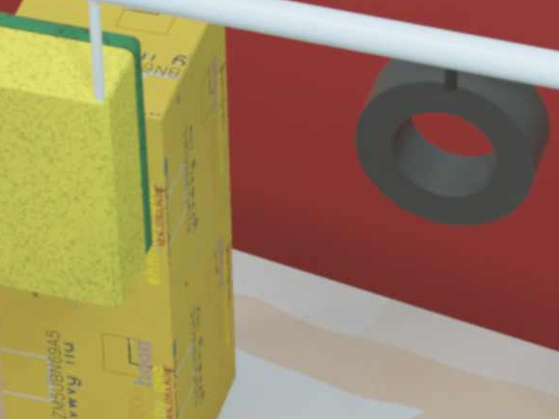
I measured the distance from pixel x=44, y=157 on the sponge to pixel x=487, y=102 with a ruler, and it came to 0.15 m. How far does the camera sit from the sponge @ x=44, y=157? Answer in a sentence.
The sponge @ x=44, y=157 is at a depth of 1.171 m.
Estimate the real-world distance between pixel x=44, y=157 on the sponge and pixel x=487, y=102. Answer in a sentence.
The straight-line distance between pixel x=44, y=157 on the sponge and pixel x=487, y=102 is 0.15 m.
